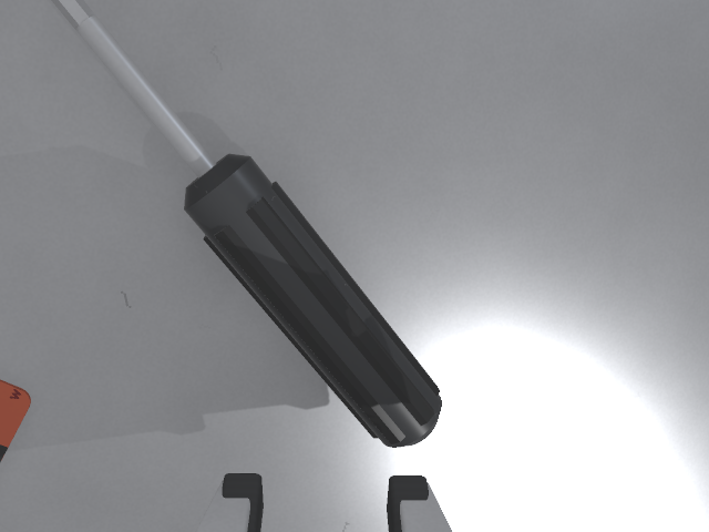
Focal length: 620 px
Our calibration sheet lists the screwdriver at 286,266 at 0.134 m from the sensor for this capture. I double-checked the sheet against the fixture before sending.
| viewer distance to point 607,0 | 0.16 m |
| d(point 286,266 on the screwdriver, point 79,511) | 0.085 m |
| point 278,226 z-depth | 0.132 m |
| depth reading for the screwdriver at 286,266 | 0.134 m |
